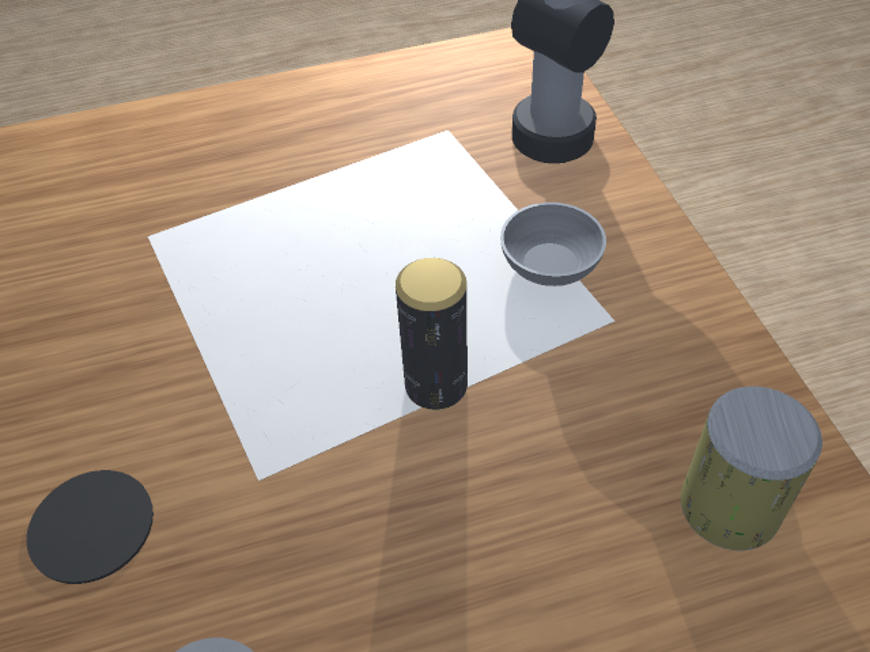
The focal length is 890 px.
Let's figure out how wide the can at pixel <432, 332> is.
roughly 5.1 centimeters
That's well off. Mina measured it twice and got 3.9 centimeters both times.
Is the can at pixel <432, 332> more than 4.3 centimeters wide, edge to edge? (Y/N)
N
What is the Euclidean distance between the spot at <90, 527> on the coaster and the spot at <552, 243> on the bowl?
roughly 36.7 centimeters
